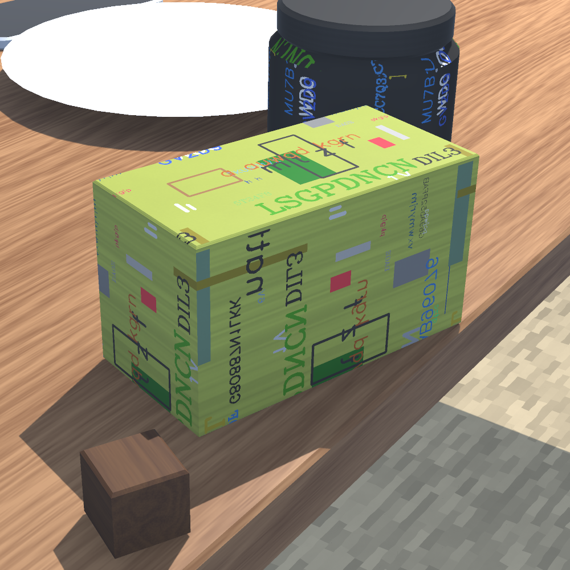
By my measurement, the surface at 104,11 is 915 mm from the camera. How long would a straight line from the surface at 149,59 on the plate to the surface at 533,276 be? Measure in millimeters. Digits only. 369
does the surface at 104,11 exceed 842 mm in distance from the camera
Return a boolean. True
